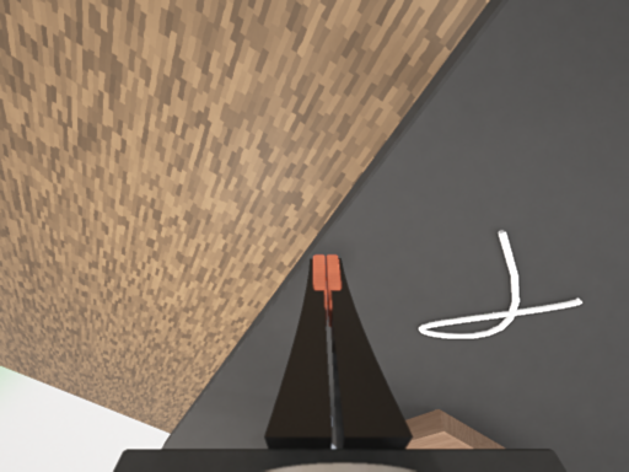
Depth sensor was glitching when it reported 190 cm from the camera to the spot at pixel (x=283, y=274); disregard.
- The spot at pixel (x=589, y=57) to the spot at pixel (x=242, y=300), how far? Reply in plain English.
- Straight-line distance, the spot at pixel (x=589, y=57) to the spot at pixel (x=242, y=300): 178.1 cm.
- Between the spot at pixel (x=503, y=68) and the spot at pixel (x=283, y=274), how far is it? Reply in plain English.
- A string stretched from the spot at pixel (x=283, y=274) to the spot at pixel (x=503, y=68) would measure 144.9 cm.
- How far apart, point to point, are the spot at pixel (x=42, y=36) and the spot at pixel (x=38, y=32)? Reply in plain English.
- As the crow flies, the spot at pixel (x=42, y=36) to the spot at pixel (x=38, y=32) is 1.5 cm.
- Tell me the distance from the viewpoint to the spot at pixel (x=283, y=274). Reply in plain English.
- The spot at pixel (x=283, y=274) sits 151.3 cm from the camera.
